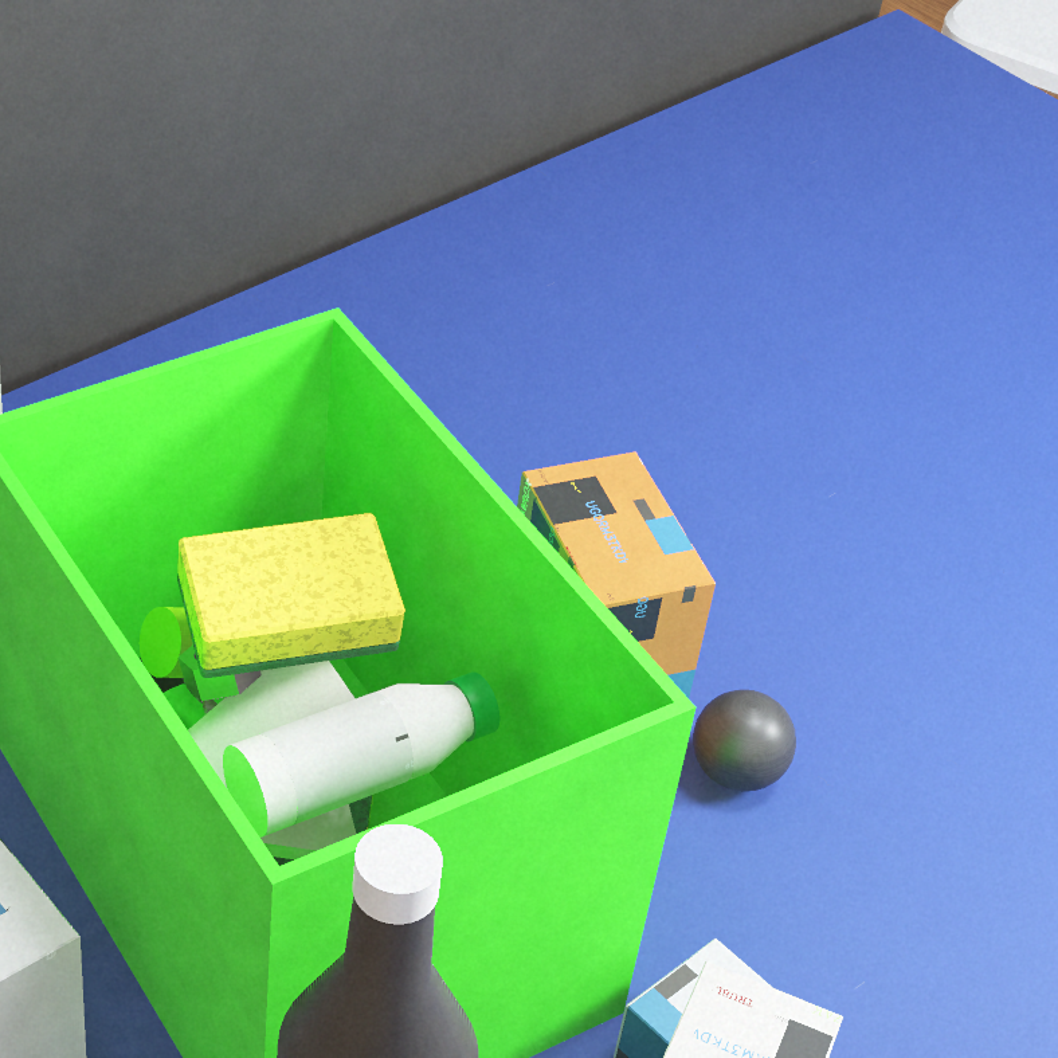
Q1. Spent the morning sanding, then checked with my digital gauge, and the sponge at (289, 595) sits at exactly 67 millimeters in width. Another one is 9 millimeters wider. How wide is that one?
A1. 76 millimeters

